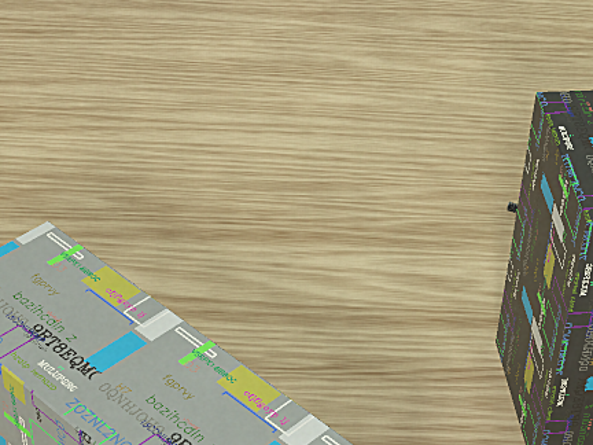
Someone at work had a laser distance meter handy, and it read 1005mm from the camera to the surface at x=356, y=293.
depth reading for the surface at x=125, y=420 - 634mm
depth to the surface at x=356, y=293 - 1005mm
